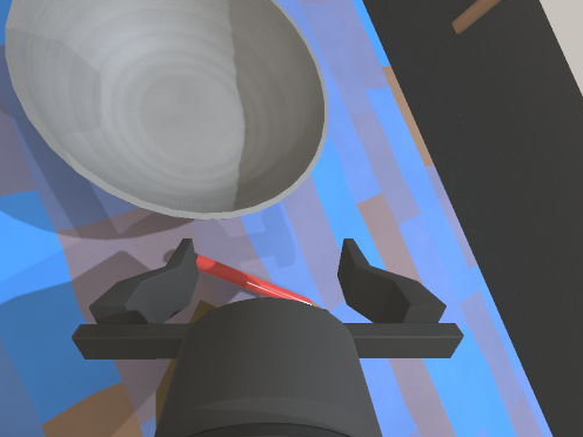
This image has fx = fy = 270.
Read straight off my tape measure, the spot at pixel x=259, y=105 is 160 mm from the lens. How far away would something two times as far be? 320 mm
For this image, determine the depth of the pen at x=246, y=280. 134 mm
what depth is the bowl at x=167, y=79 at 141 mm
